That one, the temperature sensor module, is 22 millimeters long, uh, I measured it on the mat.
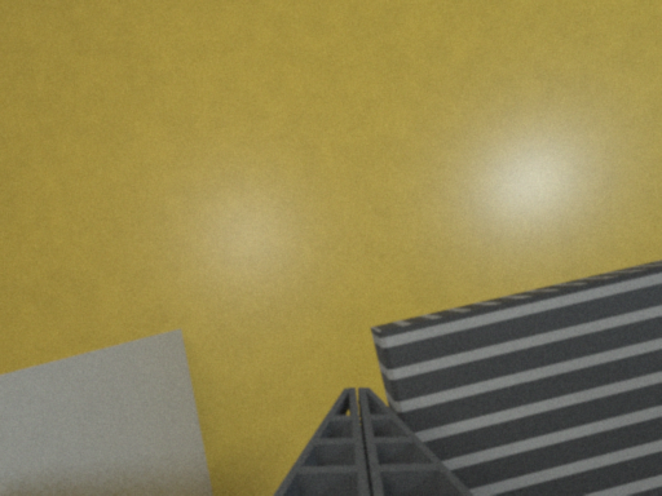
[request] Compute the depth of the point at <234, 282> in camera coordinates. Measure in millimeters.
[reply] 1110 millimeters
